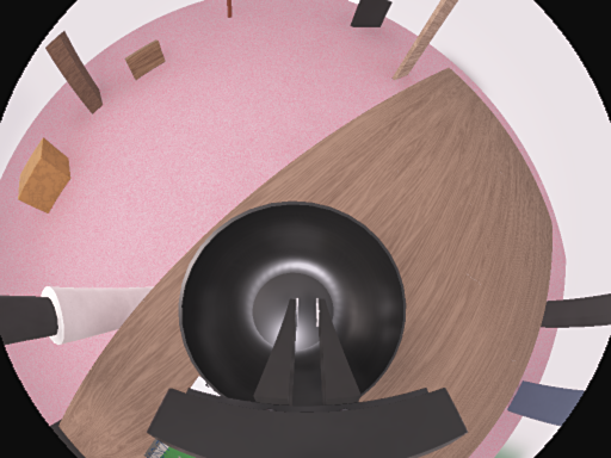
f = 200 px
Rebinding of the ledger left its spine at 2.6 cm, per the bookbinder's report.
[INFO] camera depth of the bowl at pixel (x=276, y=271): 18.9 cm
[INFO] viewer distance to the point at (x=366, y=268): 18.4 cm
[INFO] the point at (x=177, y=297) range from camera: 17 cm
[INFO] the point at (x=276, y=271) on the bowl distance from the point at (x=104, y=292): 36.3 cm
